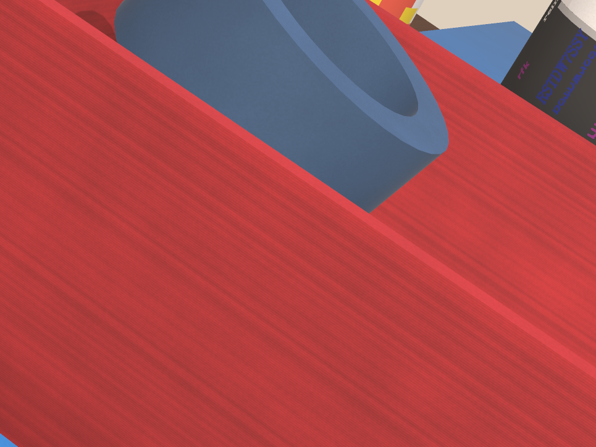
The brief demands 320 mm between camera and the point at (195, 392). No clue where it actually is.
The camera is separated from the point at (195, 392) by 340 mm.
